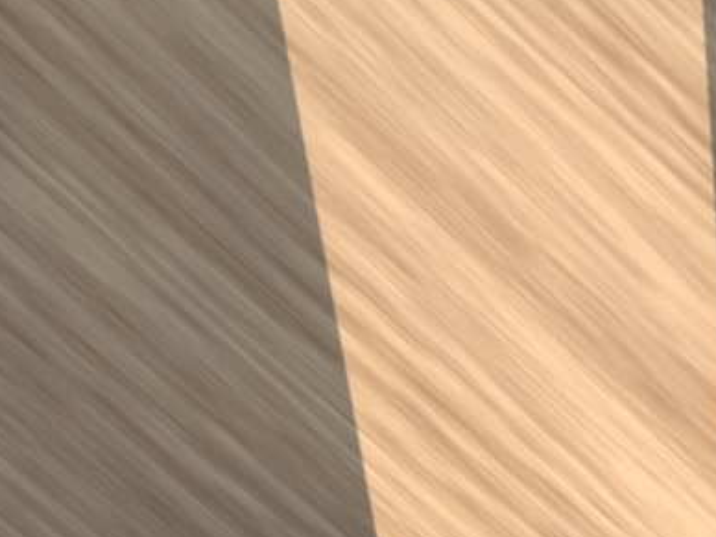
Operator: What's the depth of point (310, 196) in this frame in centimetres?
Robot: roughly 16 centimeters
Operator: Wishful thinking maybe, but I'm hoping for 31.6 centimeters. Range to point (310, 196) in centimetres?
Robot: roughly 16 centimeters
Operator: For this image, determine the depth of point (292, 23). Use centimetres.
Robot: roughly 15.2 centimeters
